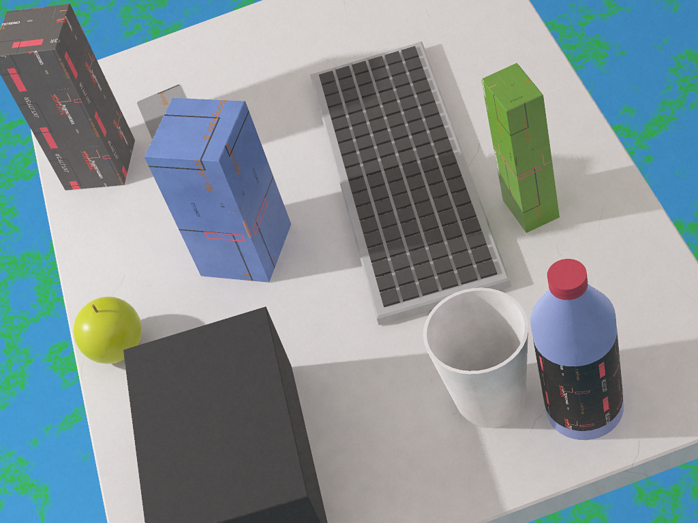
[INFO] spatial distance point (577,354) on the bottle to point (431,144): 0.398 metres.
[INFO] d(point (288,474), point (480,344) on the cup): 0.221 metres.
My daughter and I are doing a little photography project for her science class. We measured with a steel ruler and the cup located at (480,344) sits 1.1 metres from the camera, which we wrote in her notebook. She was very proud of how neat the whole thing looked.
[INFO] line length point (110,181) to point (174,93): 0.137 metres.
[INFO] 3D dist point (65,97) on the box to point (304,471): 0.473 metres.
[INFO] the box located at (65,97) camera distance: 1.265 metres.
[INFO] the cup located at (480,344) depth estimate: 1.1 metres.
